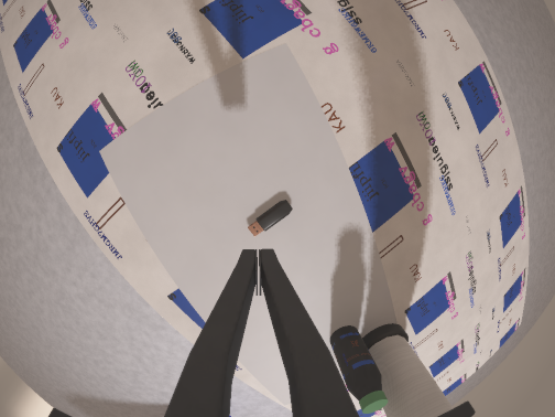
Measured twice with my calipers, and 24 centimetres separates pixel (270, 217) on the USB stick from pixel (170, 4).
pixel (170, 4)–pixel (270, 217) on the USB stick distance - 24 centimetres.
